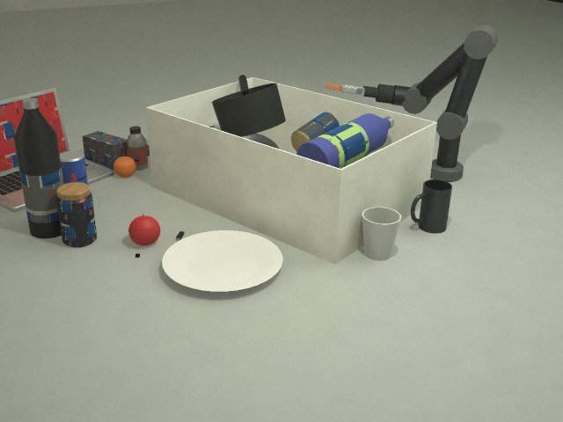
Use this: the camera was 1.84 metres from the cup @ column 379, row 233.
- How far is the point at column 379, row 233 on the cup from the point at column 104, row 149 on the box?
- 1.13 metres
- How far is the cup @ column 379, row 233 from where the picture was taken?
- 1.84 metres
